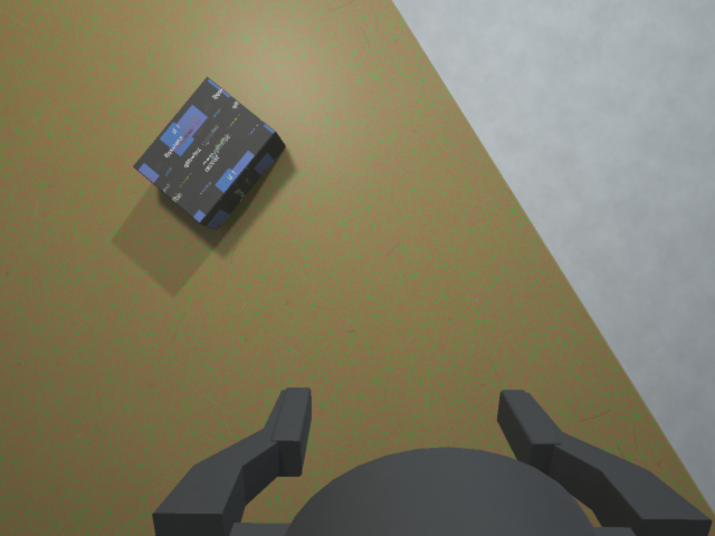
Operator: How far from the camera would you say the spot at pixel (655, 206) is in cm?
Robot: 91.6 cm
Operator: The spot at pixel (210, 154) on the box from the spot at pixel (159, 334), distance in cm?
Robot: 14.2 cm
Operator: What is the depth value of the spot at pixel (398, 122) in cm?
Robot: 30.7 cm
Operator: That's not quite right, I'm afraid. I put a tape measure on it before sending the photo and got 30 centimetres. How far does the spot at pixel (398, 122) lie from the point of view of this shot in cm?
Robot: 30 cm
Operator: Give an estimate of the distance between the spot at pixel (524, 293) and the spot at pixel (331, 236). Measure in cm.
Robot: 14.4 cm
